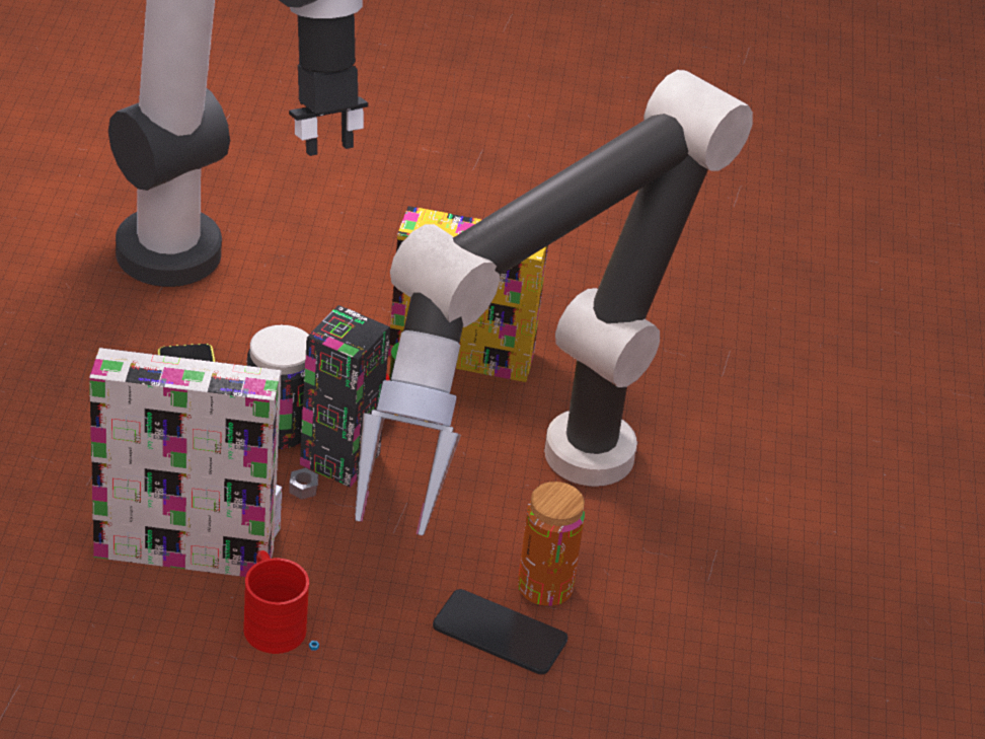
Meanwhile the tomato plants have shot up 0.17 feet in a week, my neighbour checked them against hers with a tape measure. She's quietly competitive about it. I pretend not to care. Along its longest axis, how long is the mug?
Roughly 0.3 feet
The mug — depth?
Roughly 8.4 feet
